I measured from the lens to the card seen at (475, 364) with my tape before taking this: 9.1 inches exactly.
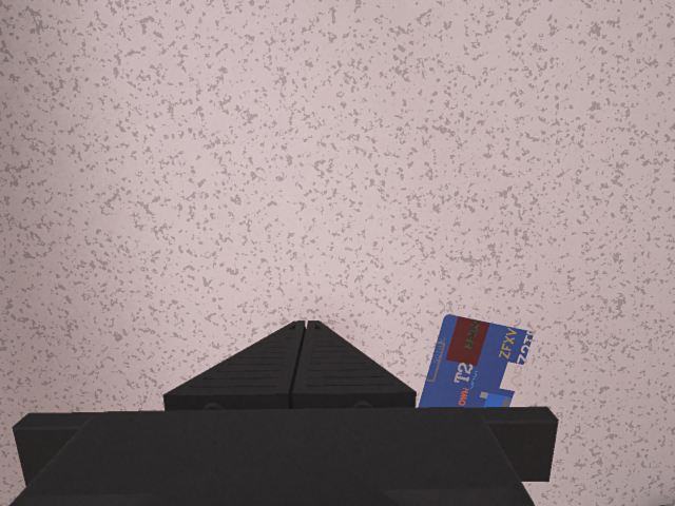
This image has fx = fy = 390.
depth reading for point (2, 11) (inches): 7.6
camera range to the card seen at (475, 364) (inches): 9.1
